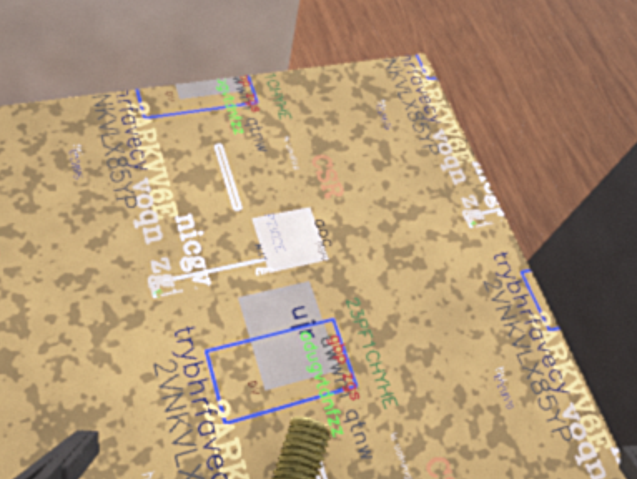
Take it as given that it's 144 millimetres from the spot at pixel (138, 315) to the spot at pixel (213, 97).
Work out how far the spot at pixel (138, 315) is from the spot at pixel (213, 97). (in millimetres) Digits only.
144
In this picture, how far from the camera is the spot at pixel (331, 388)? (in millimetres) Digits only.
334
